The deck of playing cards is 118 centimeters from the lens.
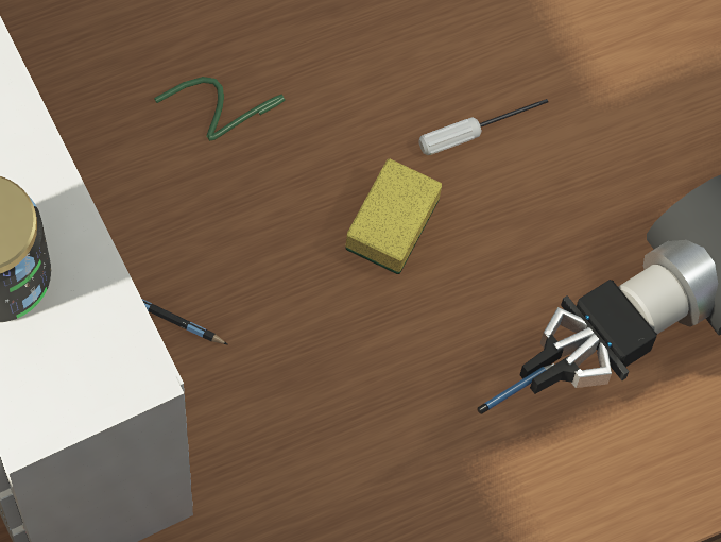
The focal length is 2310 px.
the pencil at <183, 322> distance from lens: 228 centimeters.
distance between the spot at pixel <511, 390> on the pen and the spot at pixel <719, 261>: 23 centimeters.
